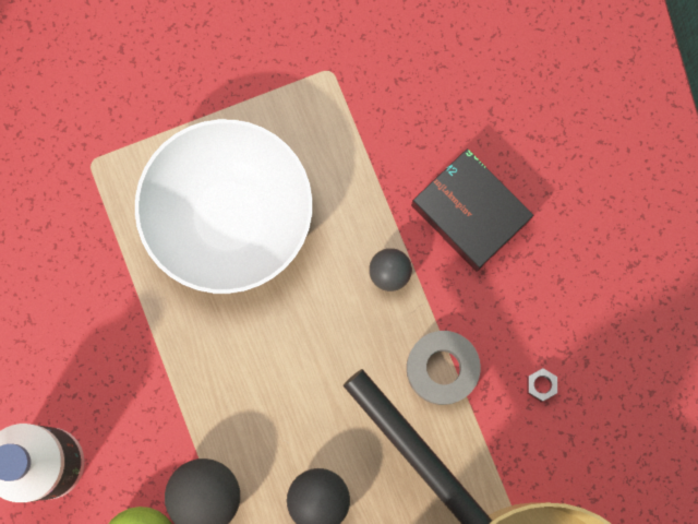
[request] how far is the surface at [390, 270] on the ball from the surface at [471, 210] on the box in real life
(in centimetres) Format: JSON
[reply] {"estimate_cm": 9.5}
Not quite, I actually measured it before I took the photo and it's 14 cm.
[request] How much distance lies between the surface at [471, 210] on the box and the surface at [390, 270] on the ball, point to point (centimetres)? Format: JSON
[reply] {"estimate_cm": 14}
